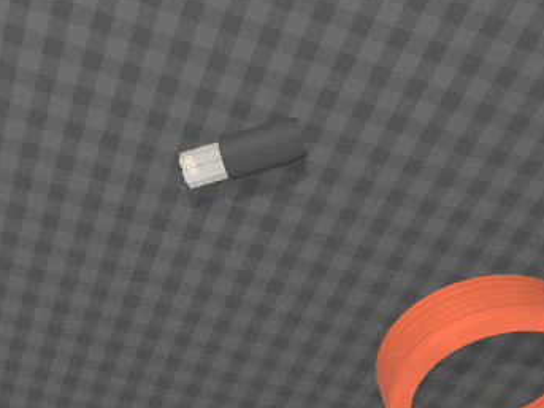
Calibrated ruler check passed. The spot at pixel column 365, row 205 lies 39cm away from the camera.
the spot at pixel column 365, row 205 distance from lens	39cm
